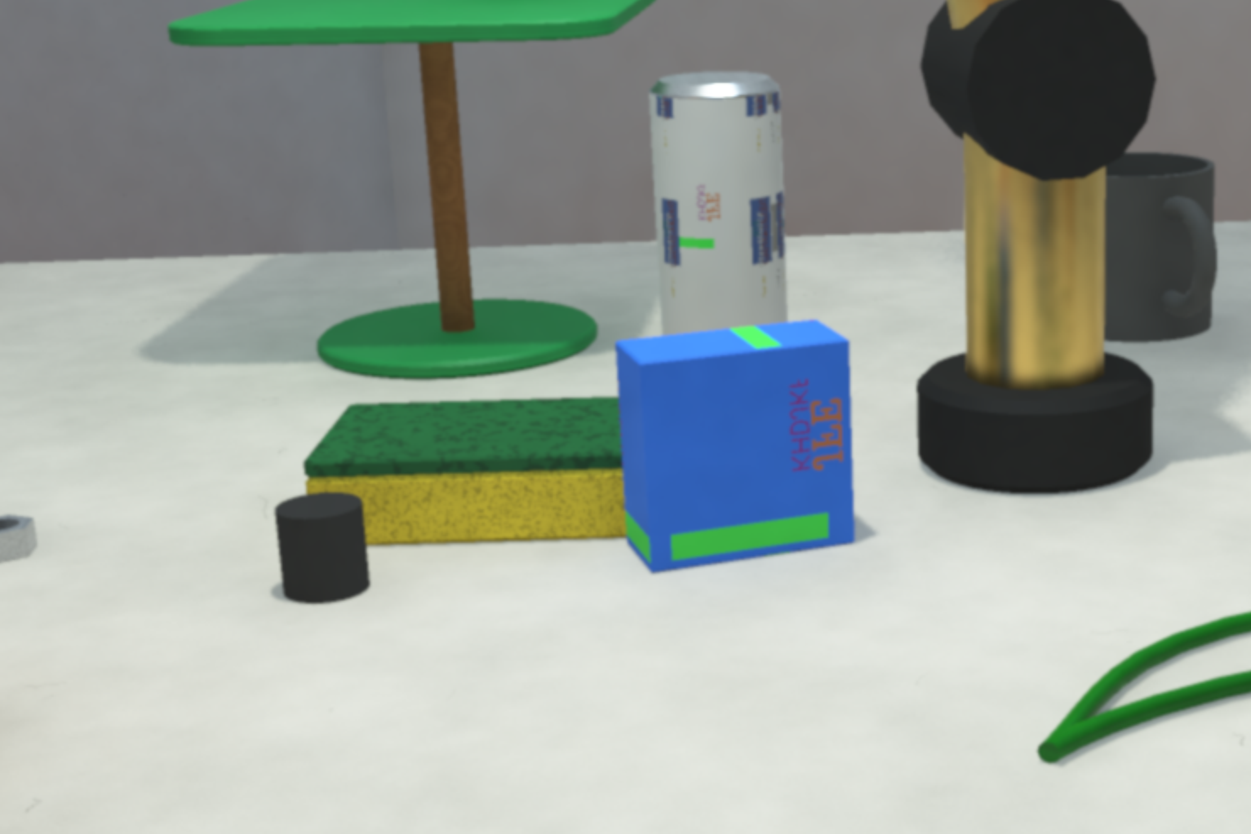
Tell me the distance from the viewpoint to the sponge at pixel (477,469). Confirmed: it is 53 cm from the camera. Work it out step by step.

Distance: about 53.0 cm (from the question)
So the depth is 53.0 cm.
